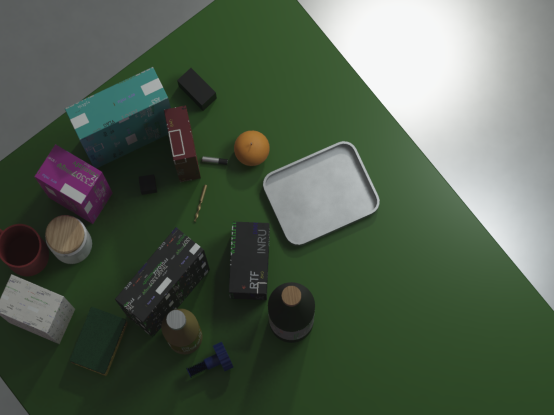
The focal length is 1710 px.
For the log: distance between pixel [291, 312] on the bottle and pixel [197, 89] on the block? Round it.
0.5 meters
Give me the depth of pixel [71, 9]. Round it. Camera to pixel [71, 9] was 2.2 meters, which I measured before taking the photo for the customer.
2.2 meters
